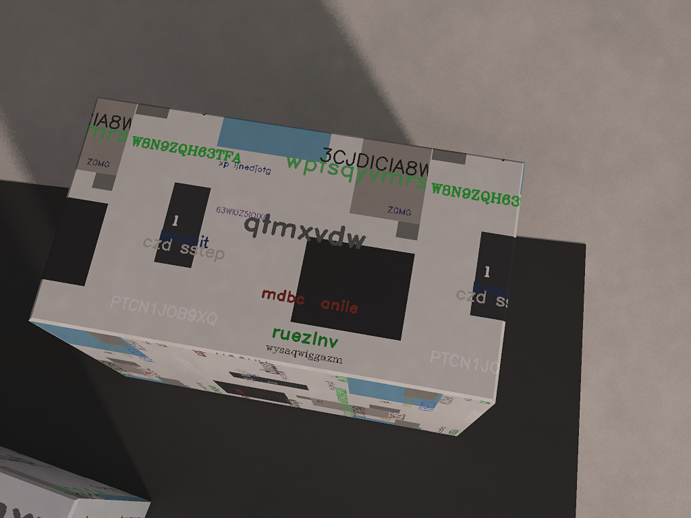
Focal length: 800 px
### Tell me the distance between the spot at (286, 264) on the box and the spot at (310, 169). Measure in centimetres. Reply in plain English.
As the crow flies, the spot at (286, 264) on the box to the spot at (310, 169) is 2.7 cm.

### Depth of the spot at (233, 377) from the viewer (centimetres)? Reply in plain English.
The range from the camera to the spot at (233, 377) is 24 cm.

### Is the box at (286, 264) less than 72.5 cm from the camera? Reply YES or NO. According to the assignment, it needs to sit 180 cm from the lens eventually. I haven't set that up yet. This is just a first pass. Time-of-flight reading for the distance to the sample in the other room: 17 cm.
YES.

